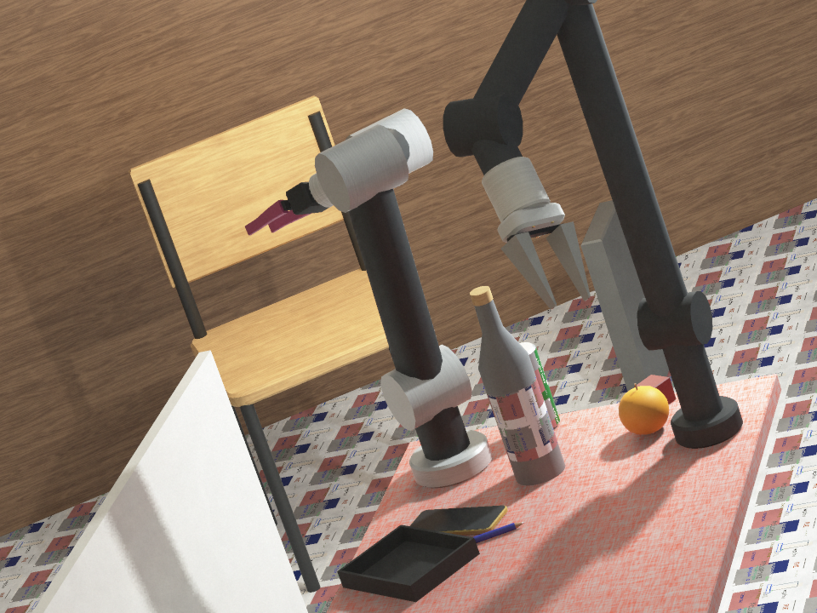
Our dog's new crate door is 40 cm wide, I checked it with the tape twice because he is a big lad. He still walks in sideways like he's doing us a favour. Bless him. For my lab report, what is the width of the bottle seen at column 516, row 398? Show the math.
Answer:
Depth ≈ 475.0 cm
Edges: (486, 393), (535, 376)
Apparent size = √((535 - 486)² + (393 - 376)²) = 52 px
Focal length ≈ 3290 px
Physical size = depth × apparent size / focal length = 475.0 × 52 / 3290 = 7.5 cm
